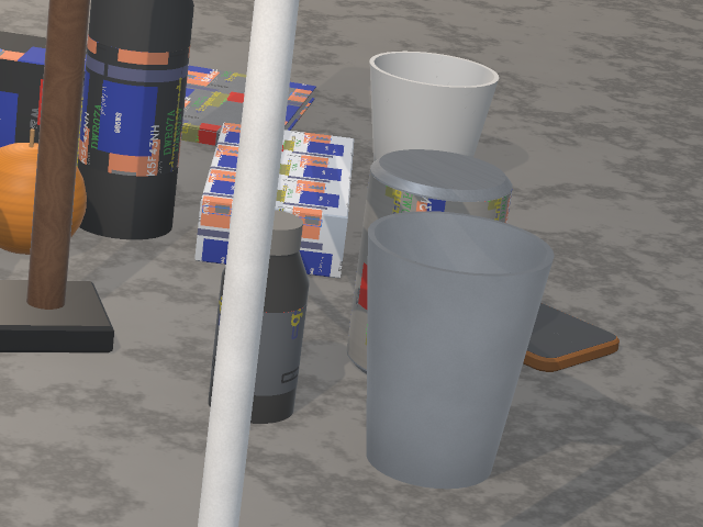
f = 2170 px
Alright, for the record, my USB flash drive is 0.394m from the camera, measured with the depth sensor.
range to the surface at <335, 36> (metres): 1.822
